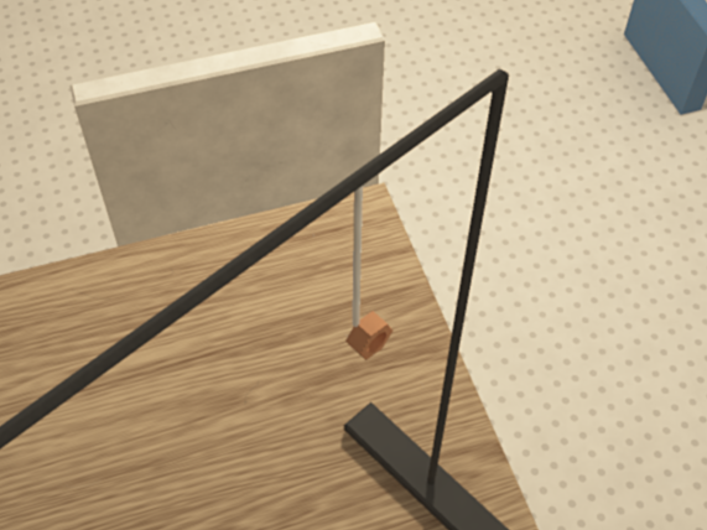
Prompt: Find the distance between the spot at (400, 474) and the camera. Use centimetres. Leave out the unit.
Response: 74.7

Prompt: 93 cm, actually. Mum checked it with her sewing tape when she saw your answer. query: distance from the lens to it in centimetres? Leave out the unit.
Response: 93

